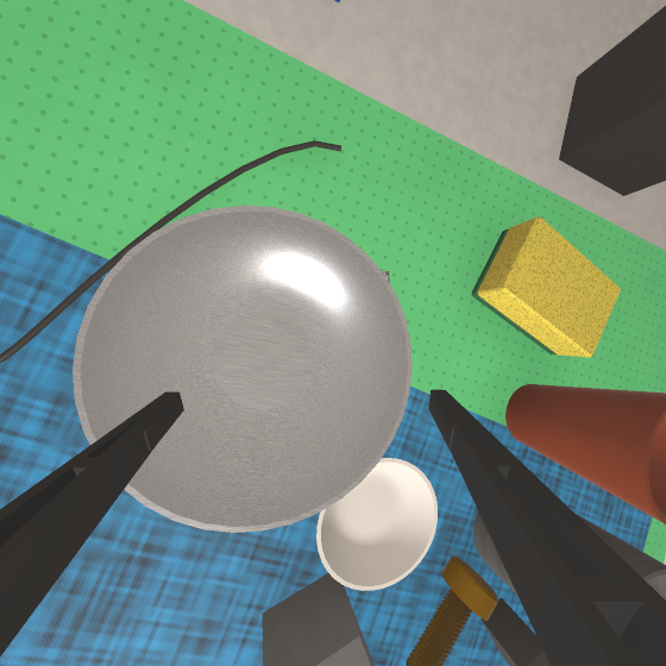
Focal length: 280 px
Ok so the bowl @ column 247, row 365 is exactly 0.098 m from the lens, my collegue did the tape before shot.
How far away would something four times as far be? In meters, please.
0.392 m
